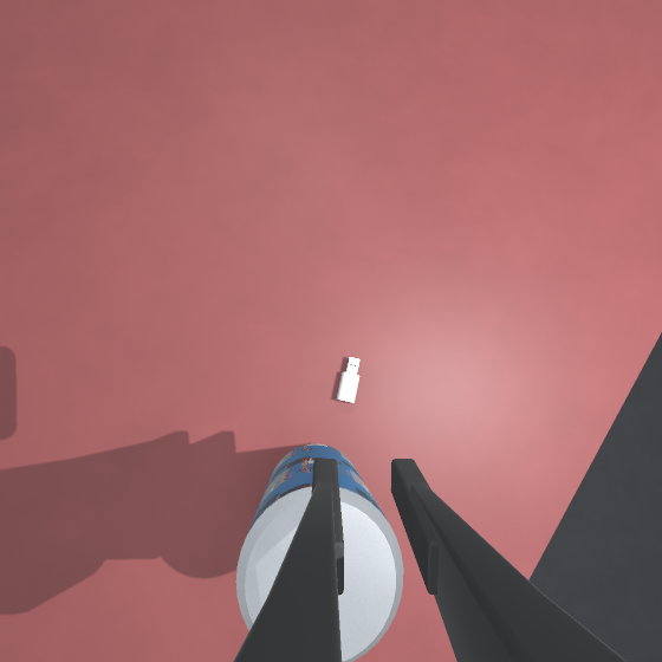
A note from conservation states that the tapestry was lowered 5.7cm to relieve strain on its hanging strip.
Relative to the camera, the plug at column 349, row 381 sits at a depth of 25.9cm.
